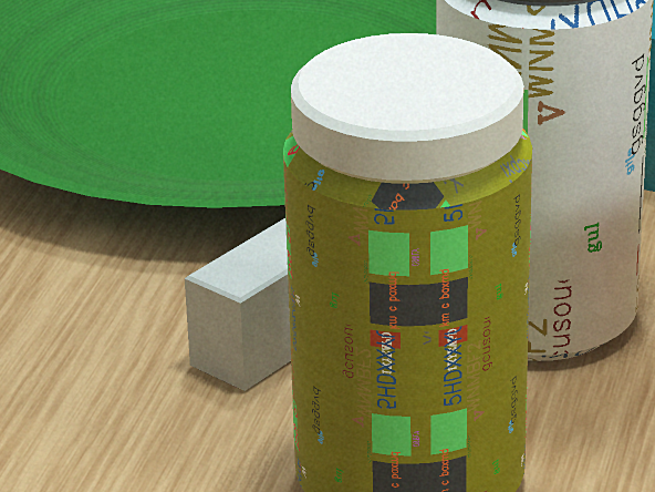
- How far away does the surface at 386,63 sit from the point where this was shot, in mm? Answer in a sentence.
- Its depth is about 609 millimetres.
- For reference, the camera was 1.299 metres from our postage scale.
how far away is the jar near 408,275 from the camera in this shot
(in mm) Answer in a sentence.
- It's roughly 592 millimetres from the lens.
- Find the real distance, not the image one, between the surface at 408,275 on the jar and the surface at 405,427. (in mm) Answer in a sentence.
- That's roughly 47 millimetres.
